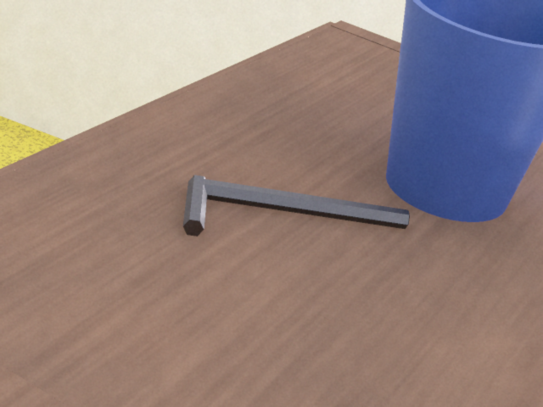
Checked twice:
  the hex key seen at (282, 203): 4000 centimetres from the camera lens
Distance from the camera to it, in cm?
4000 centimetres can't be right. It looks like about 36.1 centimetres.

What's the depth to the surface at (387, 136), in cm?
Around 43.5 centimetres.

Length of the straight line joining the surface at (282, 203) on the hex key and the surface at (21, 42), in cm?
They're about 310 centimetres apart.

